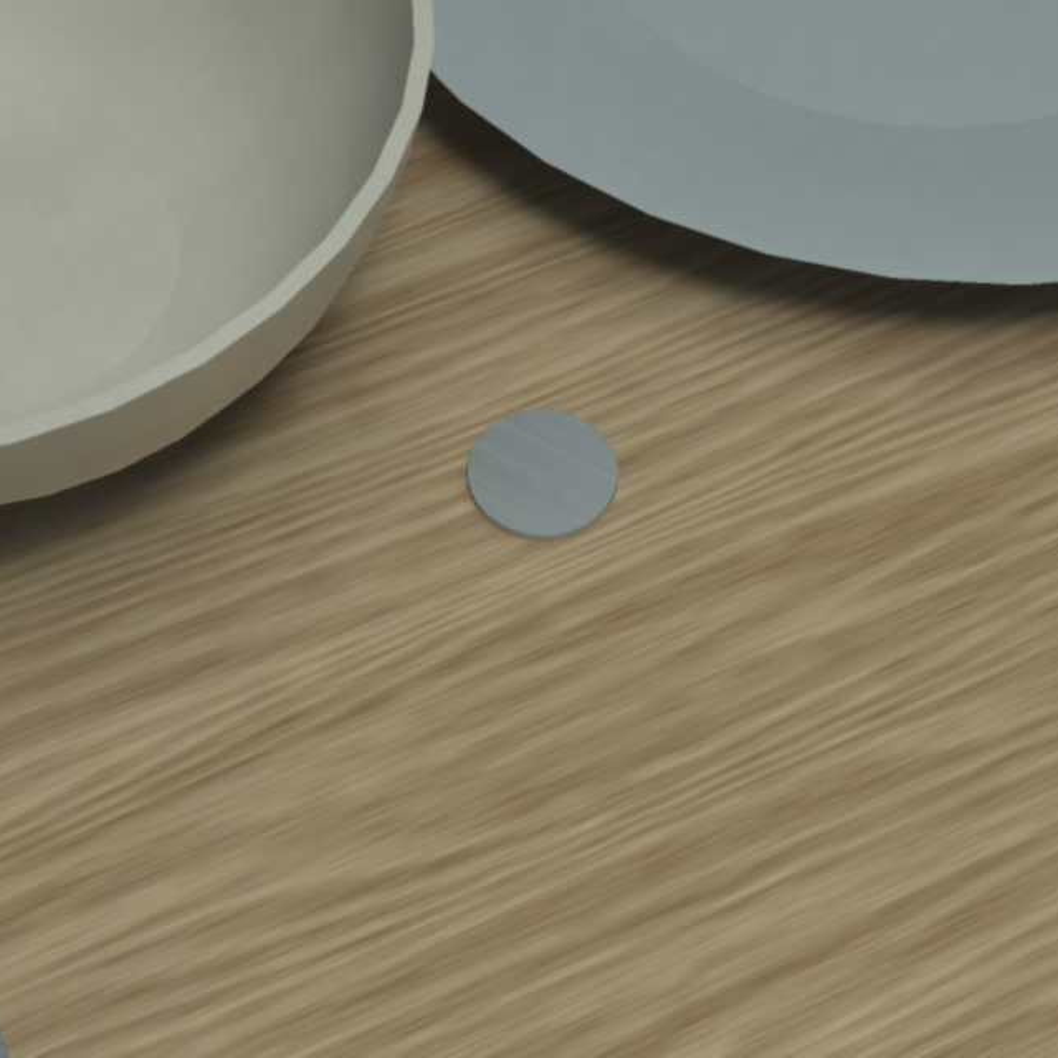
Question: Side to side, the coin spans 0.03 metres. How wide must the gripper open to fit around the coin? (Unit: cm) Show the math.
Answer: True size ≈ 3.0 cm (from the question)
No estimate is needed, so the answer is 3.0 cm.
